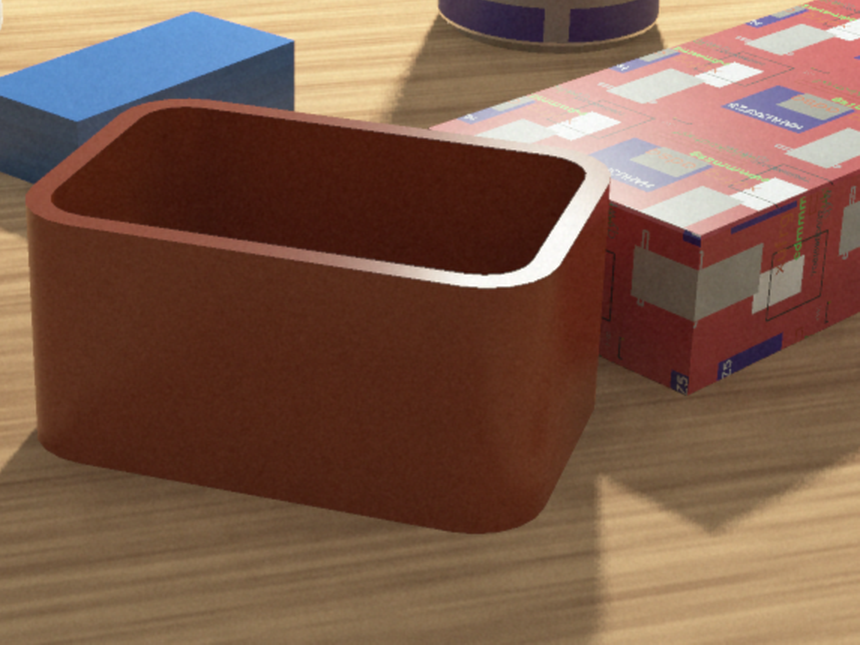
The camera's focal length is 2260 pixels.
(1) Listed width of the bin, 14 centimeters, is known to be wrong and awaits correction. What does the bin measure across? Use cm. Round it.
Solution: Somewhere near 12 centimeters.
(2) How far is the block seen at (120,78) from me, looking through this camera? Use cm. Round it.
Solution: It's 63 centimeters away.
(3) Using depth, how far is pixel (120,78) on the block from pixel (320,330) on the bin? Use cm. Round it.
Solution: Straight line: 20 centimeters.
